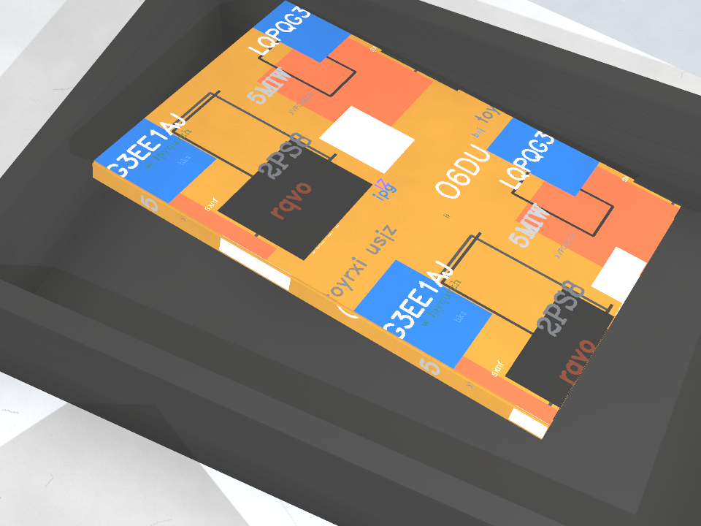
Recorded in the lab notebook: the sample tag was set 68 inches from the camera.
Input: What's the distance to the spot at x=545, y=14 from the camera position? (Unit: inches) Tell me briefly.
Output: Around 29 inches.
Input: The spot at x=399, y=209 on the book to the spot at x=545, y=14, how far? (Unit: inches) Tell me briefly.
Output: 10 inches or so.
